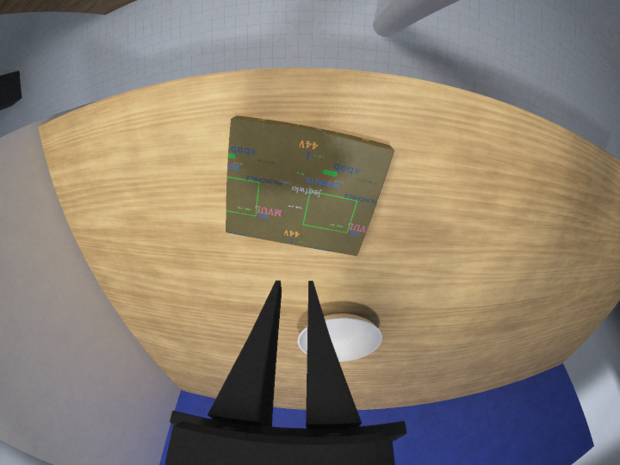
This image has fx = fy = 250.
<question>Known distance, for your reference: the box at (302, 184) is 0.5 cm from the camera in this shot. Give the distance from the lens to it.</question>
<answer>0.5 cm can't be right. It looks like about 25.2 cm.</answer>
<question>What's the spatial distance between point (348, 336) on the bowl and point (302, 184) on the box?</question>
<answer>30 cm</answer>
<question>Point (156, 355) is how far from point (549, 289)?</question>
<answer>99.1 cm</answer>
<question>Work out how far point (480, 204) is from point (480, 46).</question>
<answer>95.6 cm</answer>
